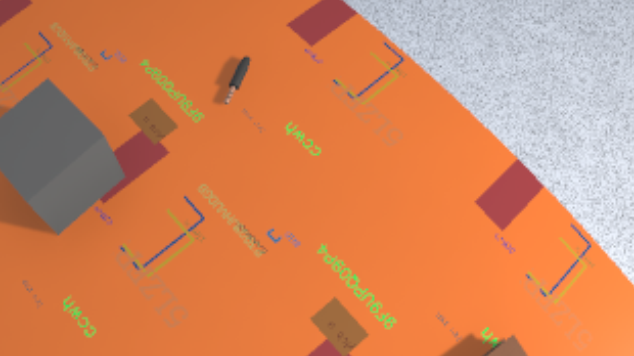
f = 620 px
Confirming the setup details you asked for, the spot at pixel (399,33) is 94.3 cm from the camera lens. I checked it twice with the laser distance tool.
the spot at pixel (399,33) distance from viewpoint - 94.3 cm
